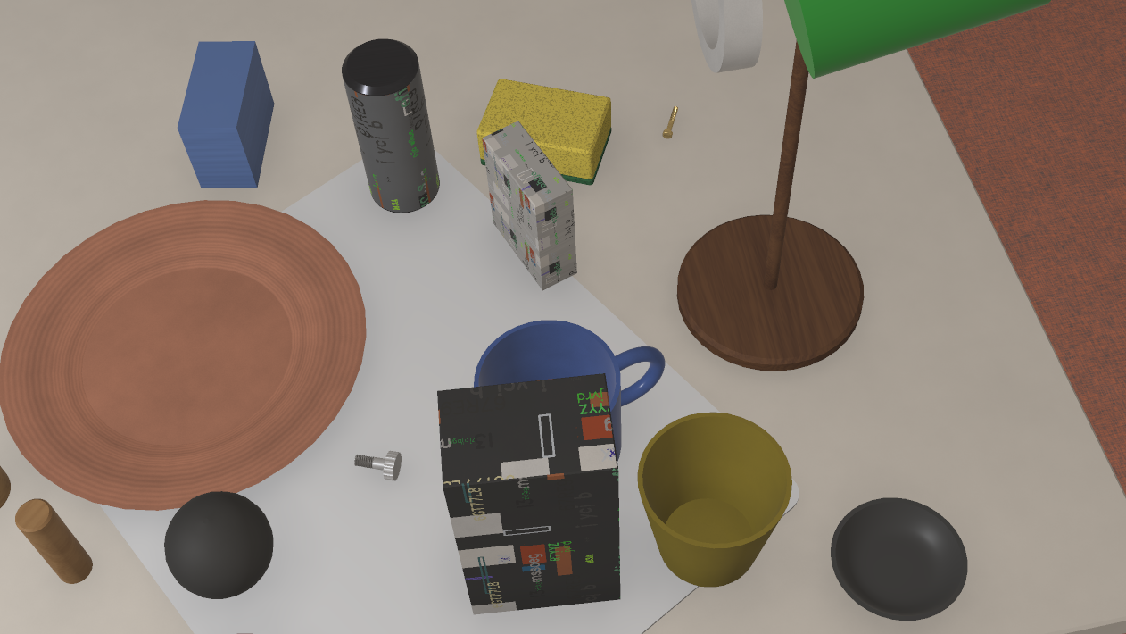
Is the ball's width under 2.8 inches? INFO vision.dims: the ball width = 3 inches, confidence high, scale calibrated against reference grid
no
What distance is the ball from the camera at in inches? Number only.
38.7
